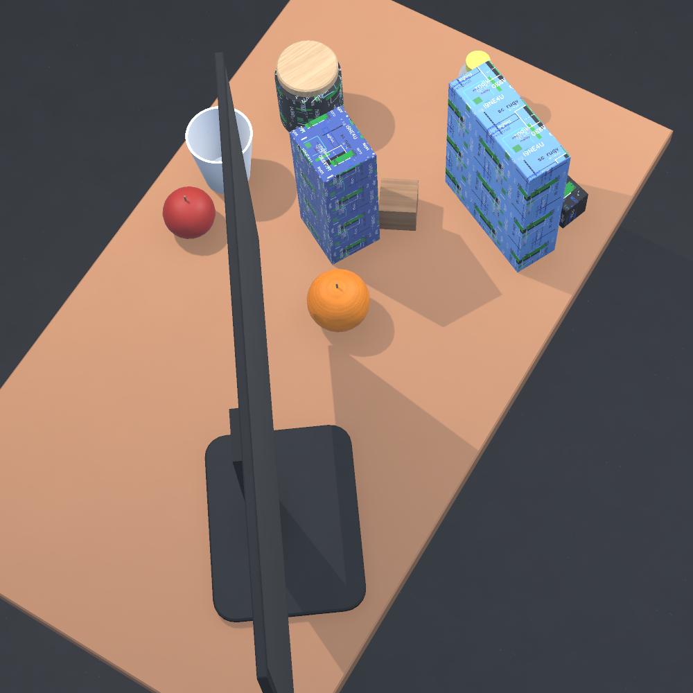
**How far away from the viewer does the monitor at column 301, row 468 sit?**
Around 5.8 feet.

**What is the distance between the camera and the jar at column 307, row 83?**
Roughly 6.1 feet.

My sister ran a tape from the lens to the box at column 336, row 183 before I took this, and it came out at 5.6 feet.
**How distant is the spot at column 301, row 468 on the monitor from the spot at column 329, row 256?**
Straight line: 0.9 feet.

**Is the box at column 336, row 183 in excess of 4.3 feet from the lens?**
yes

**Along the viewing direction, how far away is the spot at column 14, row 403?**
Depth: 5.9 feet.

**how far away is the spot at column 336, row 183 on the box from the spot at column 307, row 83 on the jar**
Straight line: 0.7 feet.

